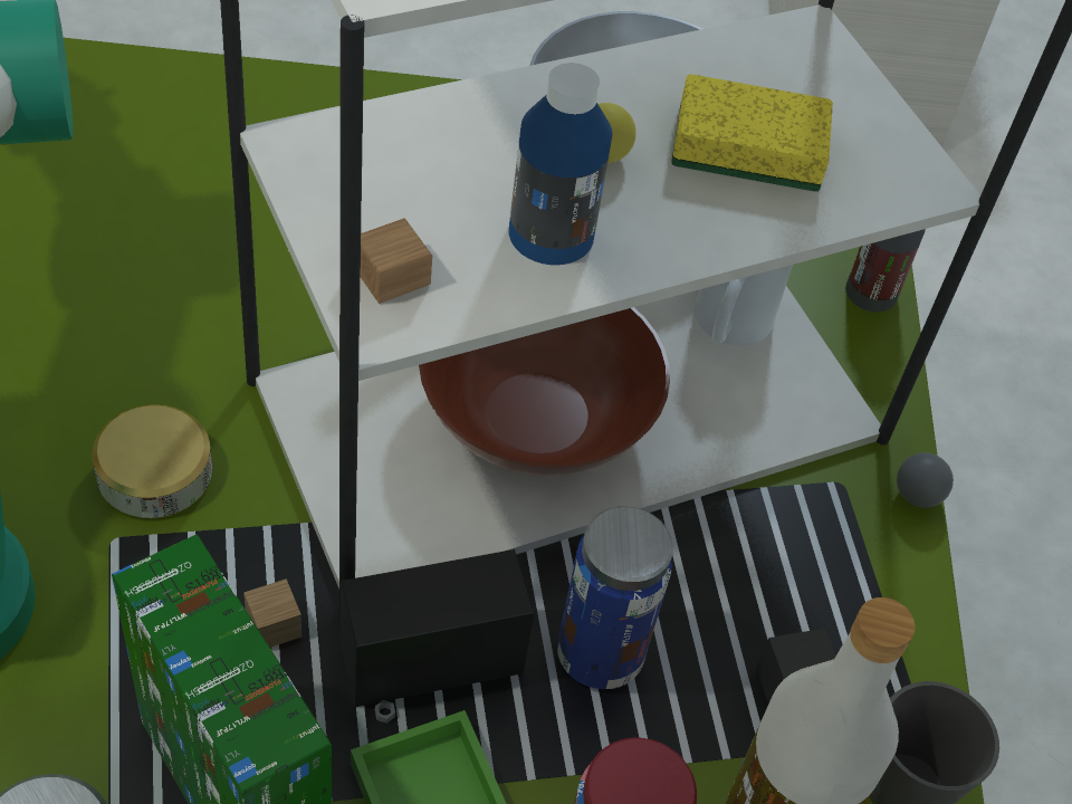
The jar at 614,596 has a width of 60 mm.
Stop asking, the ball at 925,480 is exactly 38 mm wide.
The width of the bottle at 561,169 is 49 mm.
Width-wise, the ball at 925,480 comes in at 38 mm.
